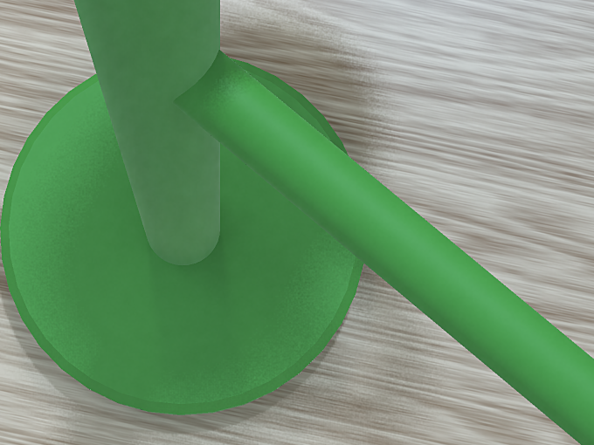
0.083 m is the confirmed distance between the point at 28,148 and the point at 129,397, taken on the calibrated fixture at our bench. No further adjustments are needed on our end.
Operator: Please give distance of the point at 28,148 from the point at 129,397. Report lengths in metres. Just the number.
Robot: 0.083
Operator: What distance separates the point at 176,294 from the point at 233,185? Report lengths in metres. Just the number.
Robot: 0.038
